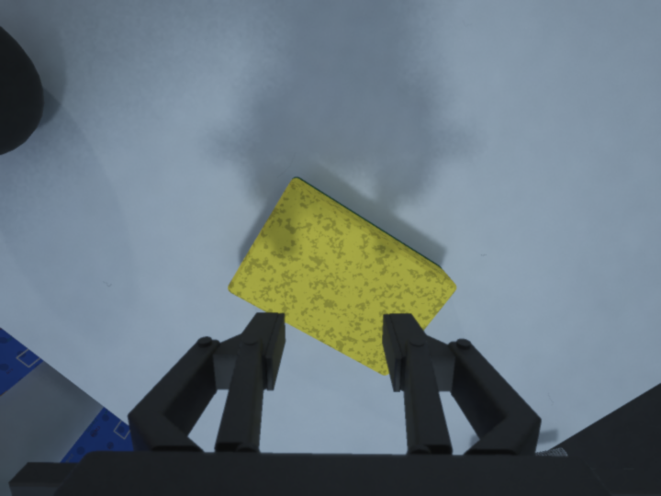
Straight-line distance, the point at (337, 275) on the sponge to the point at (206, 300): 91mm.
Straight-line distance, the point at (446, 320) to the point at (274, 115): 163mm.
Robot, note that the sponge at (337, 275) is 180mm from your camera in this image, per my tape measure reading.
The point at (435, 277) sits 181mm from the camera.
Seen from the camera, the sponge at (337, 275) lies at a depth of 180mm.
